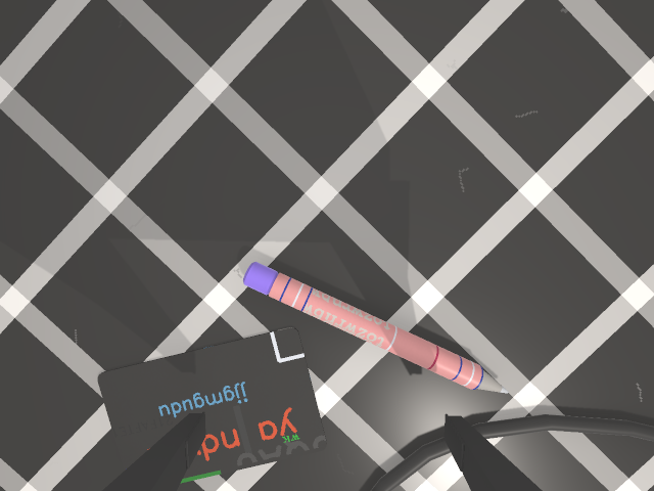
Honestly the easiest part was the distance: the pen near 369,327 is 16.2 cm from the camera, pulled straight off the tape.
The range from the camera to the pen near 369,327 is 16.2 cm.
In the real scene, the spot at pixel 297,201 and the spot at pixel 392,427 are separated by 13 cm, point to point.
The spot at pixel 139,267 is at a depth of 17.4 cm.
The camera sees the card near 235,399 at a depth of 17.7 cm.
